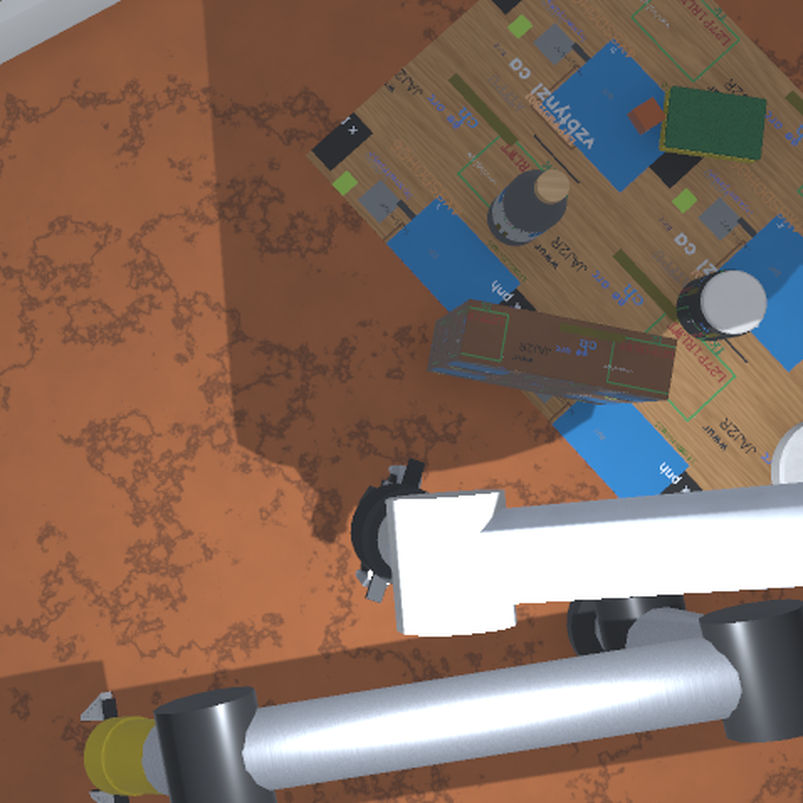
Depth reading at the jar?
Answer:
About 5.1ft.
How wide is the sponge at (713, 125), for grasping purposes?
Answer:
About 0.2ft.
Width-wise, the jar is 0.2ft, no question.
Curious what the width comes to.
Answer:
0.2ft.
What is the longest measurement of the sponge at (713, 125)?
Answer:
About 0.3ft.
